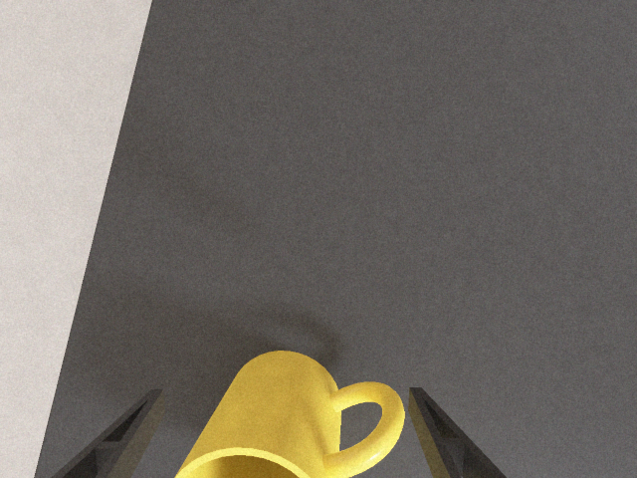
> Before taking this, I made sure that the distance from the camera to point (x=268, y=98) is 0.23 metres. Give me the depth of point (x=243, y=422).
The camera sees point (x=243, y=422) at a depth of 0.175 metres.
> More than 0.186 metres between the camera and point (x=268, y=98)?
yes
